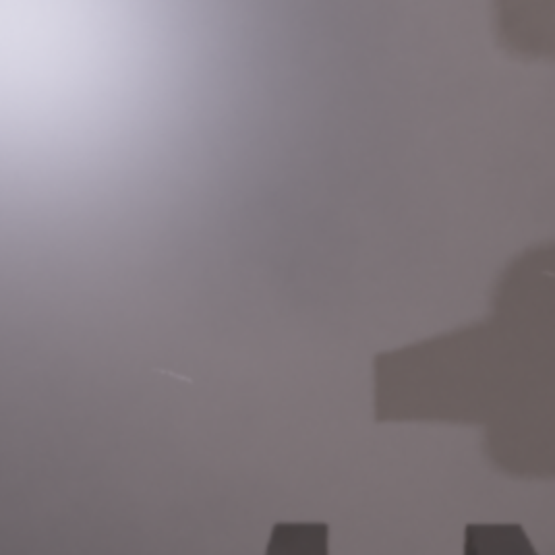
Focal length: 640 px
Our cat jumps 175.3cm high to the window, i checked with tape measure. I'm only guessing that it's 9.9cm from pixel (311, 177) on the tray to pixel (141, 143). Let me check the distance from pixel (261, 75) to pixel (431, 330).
Approx. 7.4cm
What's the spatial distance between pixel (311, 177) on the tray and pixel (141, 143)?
Approx. 3.6cm
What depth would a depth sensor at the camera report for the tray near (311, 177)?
Approx. 14.1cm
